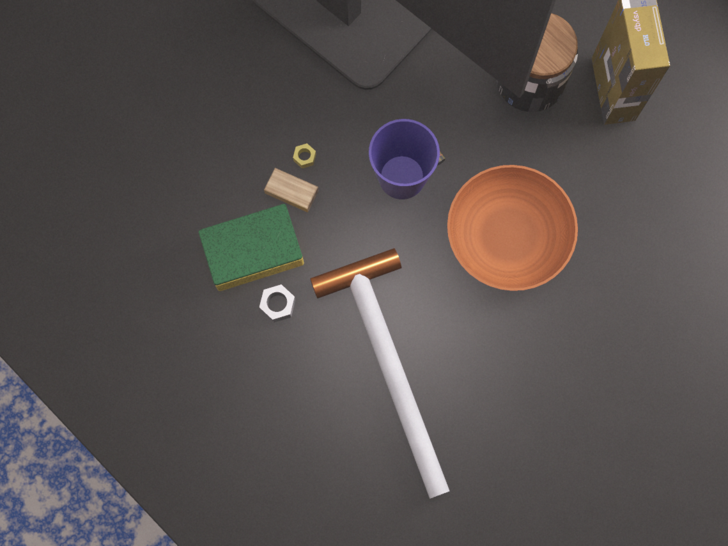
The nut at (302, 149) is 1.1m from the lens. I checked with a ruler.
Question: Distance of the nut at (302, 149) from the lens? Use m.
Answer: 1.1m

